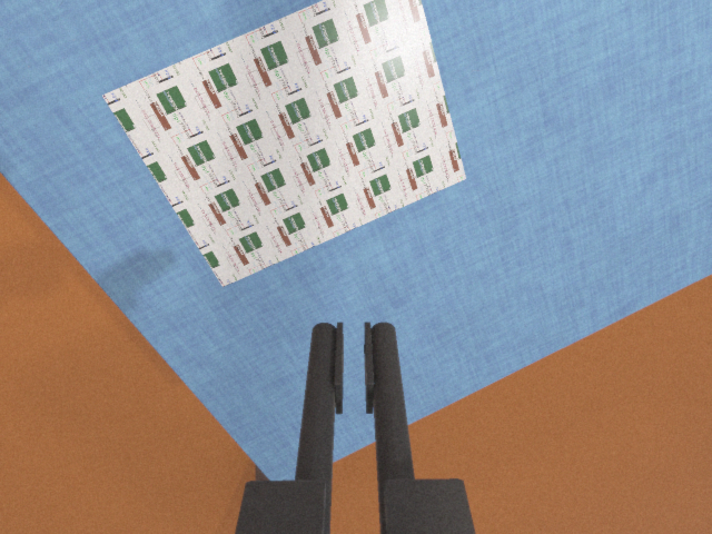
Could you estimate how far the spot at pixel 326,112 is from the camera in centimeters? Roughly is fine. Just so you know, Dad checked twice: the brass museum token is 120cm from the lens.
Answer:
approximately 40cm
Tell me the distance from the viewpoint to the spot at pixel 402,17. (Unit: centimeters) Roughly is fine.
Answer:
approximately 38cm
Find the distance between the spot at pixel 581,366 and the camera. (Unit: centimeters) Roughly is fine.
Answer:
approximately 187cm
